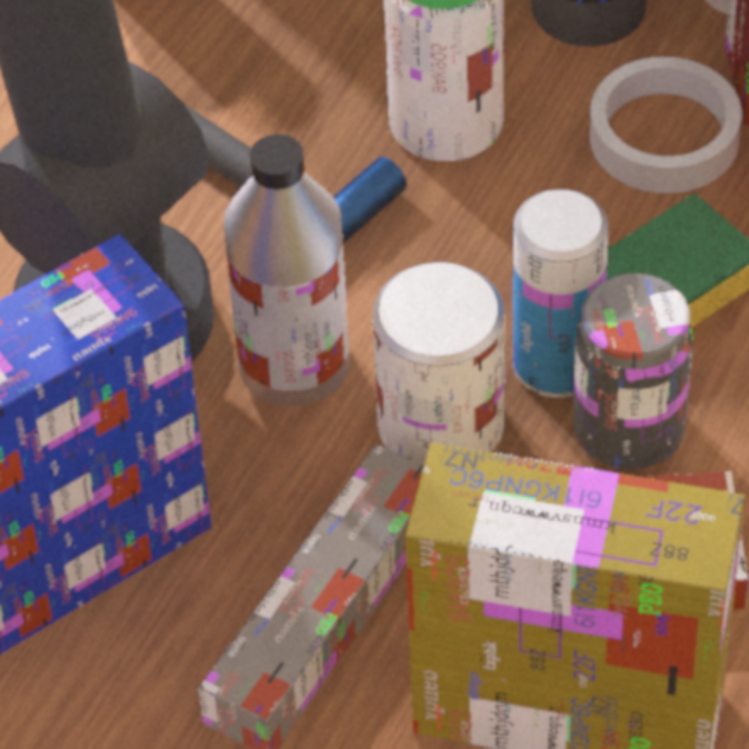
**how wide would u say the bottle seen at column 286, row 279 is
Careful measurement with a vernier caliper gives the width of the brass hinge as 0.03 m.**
Approx. 0.06 m

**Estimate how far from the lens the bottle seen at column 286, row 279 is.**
Approx. 1.73 m

